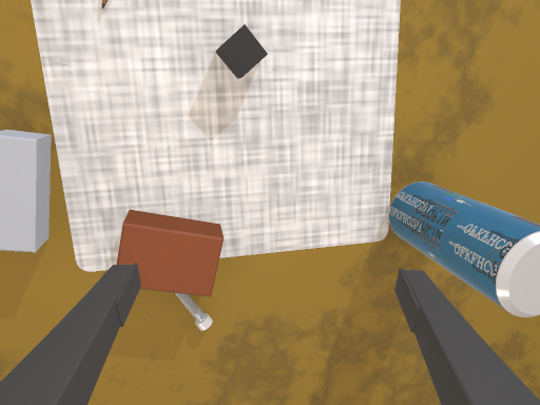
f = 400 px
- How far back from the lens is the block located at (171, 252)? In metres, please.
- 0.281 metres
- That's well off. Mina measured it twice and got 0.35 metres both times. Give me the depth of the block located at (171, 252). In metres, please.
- 0.35 metres
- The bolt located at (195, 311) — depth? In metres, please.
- 0.404 metres
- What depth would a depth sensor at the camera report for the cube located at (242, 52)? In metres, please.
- 0.331 metres
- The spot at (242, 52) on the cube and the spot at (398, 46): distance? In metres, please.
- 0.157 metres
